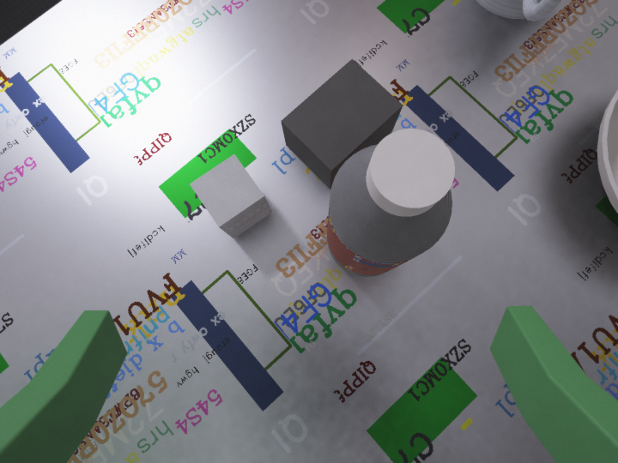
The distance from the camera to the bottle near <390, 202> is 0.136 metres.
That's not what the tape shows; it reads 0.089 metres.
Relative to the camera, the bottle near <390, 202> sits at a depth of 0.089 metres.
